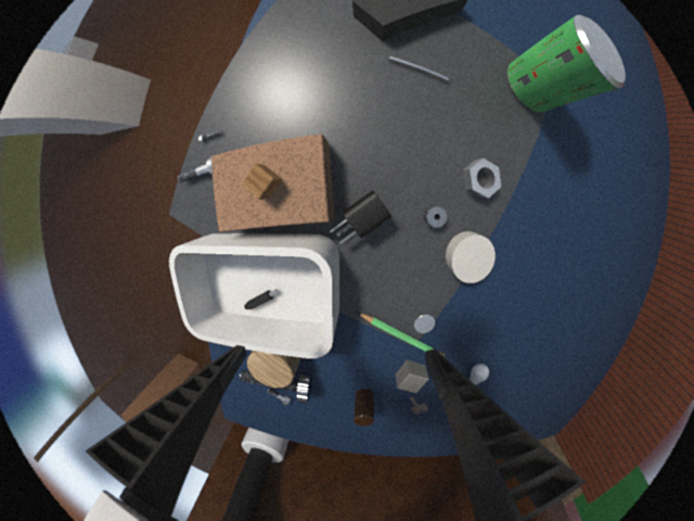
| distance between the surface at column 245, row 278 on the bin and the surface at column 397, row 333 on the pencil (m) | 0.176 |
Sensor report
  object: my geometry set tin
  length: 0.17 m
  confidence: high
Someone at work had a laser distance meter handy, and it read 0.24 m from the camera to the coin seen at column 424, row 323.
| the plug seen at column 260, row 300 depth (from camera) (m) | 0.233 |
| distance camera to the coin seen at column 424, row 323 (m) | 0.24 |
